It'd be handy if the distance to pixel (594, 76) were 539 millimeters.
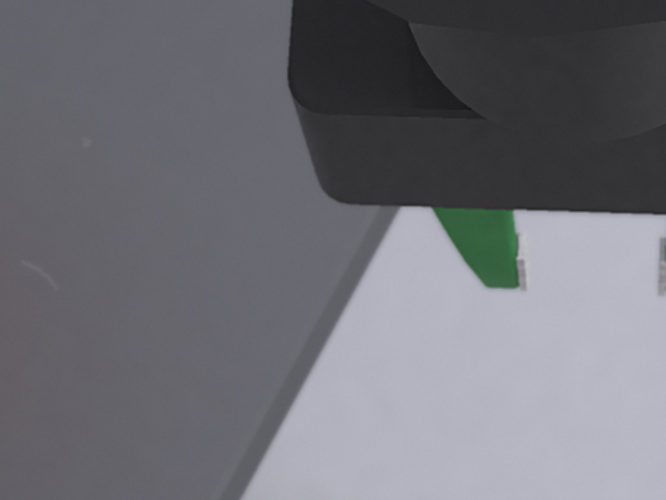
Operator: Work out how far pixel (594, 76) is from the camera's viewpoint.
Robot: It's roughly 437 millimeters from the lens.
